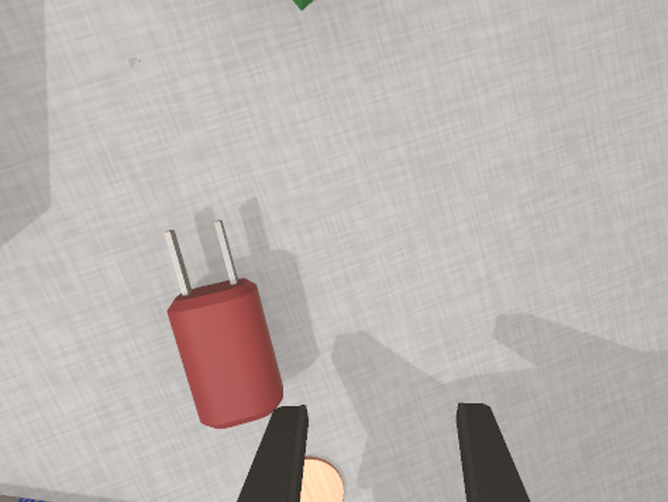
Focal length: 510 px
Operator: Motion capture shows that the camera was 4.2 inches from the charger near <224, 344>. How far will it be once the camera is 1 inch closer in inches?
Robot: 3.2 inches
